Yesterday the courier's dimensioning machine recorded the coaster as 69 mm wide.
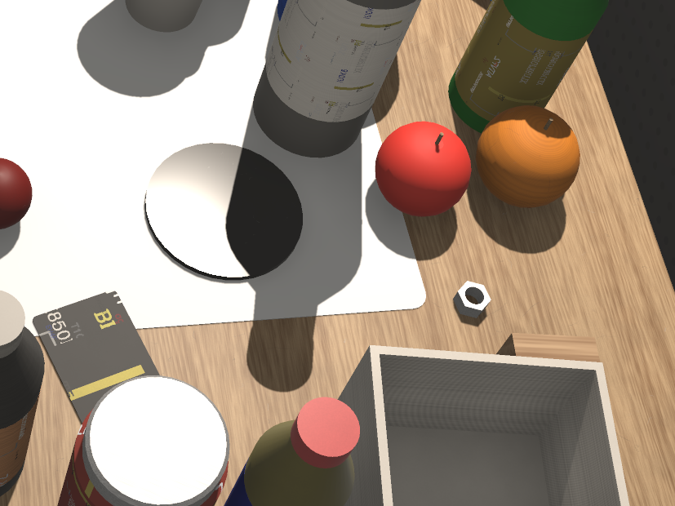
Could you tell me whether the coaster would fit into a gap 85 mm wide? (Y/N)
Y.
